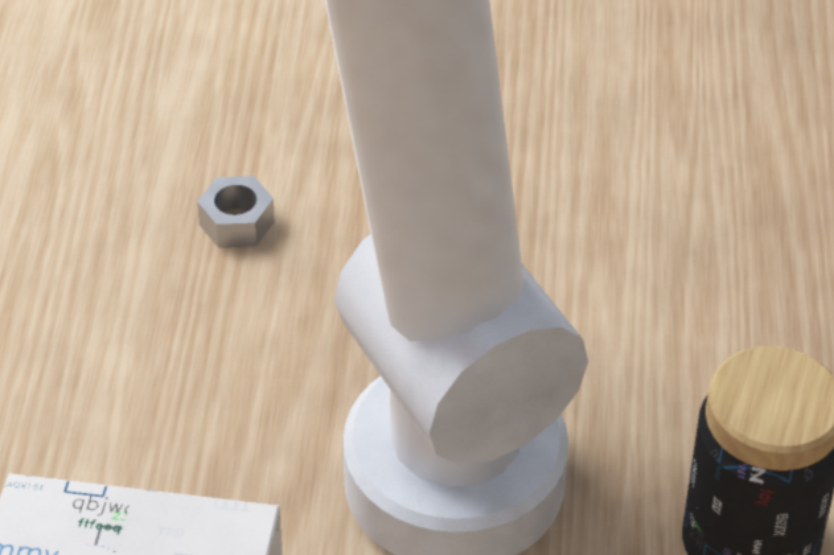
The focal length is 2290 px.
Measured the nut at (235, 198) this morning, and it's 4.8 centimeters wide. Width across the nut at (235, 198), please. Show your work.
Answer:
Real span = 4.8 cm (from the question)
There's nothing to calculate: the width is 4.8 cm.
